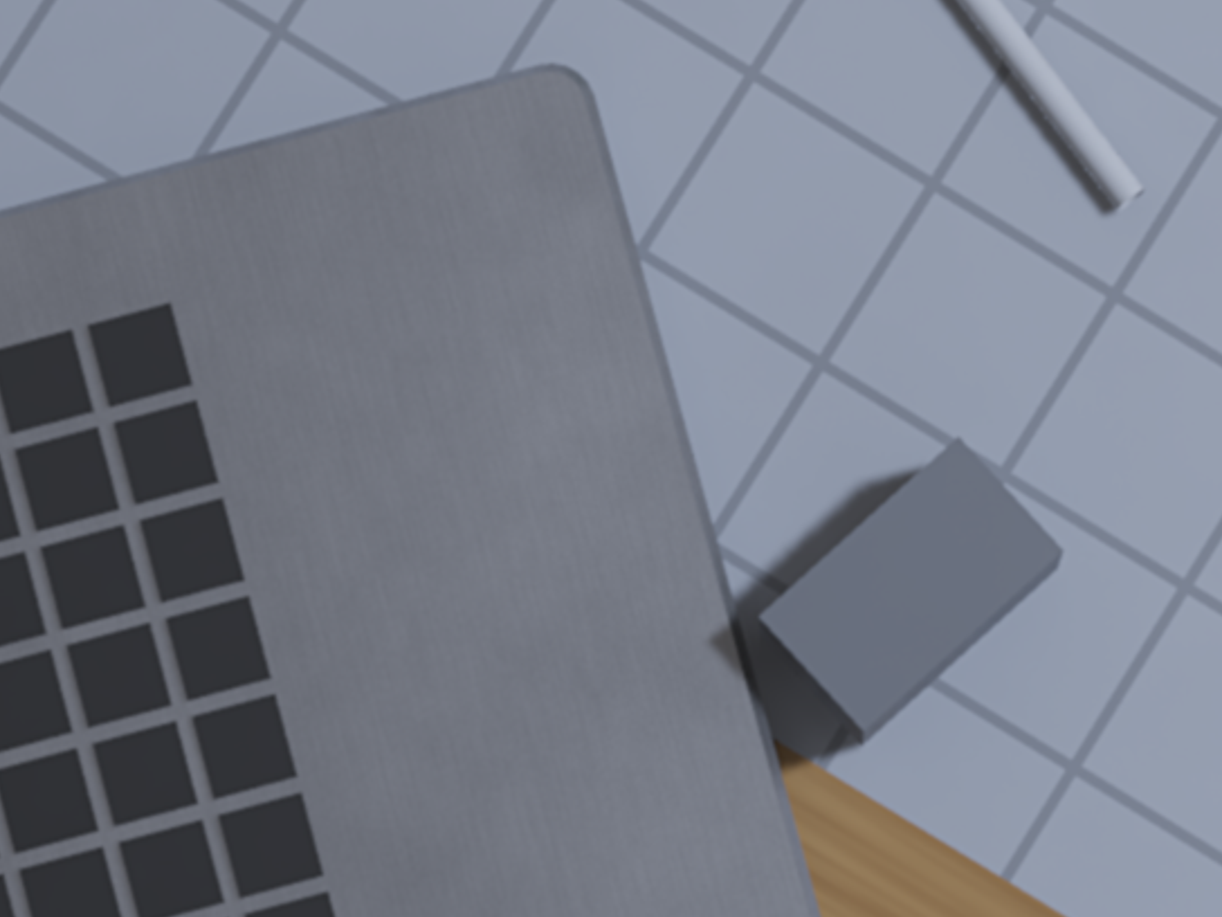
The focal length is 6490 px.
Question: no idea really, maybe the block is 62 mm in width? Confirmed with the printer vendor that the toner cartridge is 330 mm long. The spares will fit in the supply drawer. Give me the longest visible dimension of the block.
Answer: 51 mm

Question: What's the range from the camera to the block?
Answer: 1190 mm

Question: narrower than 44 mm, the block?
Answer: yes

